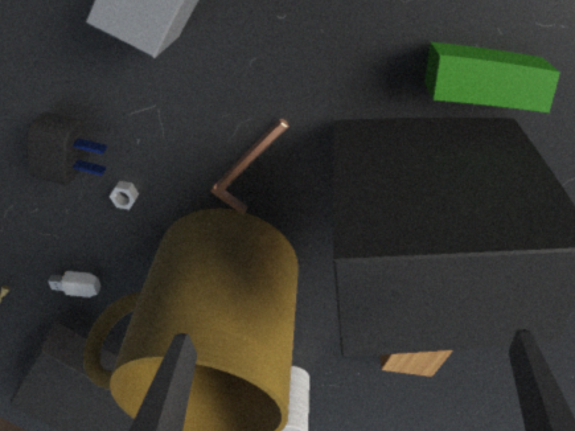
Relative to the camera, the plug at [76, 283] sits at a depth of 10.6 inches.
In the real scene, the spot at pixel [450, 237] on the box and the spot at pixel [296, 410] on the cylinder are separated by 8.4 inches, point to point.
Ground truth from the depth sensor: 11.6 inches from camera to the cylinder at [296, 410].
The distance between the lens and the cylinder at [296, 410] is 11.6 inches.
